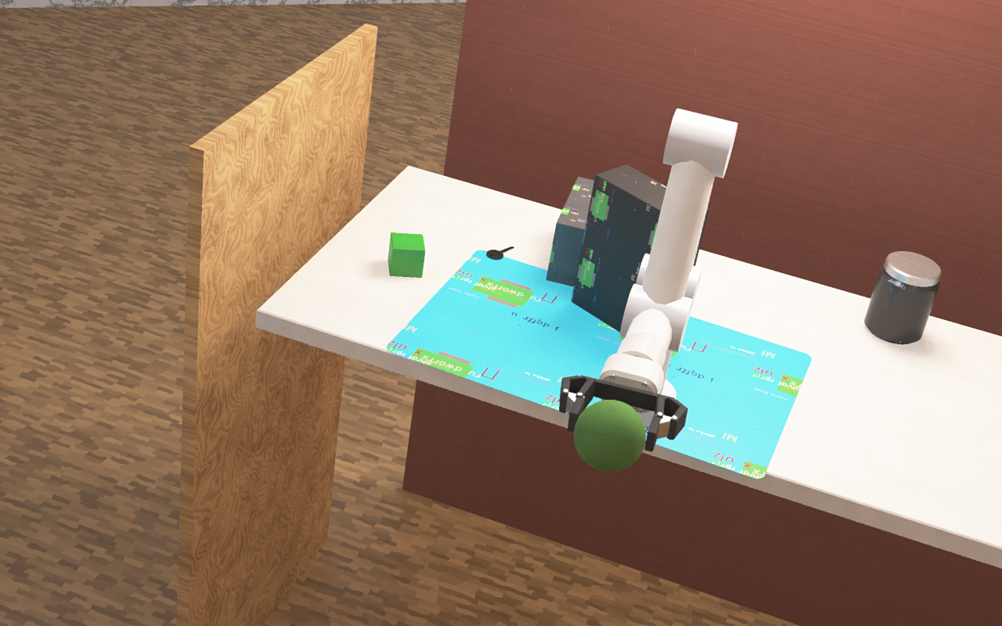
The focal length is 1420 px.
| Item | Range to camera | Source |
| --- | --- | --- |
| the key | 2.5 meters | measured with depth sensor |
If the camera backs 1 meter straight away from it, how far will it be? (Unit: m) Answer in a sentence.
That would be 3.5 meters.
